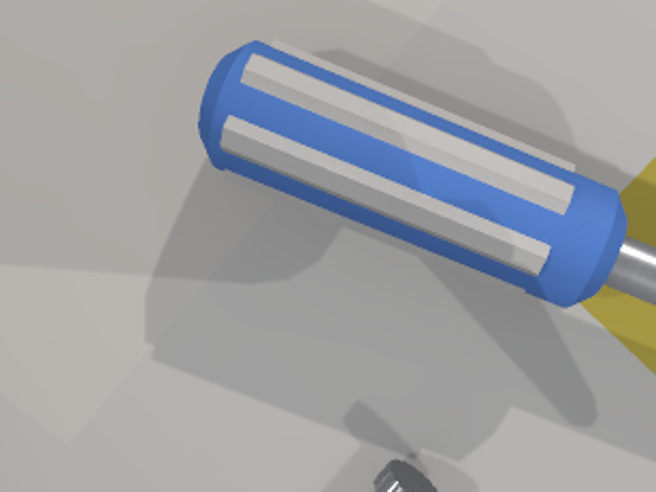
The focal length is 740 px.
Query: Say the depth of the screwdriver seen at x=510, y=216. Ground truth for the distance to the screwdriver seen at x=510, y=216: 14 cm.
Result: That's given as 14 cm.
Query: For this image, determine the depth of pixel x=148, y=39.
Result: Depth: 17.8 cm.
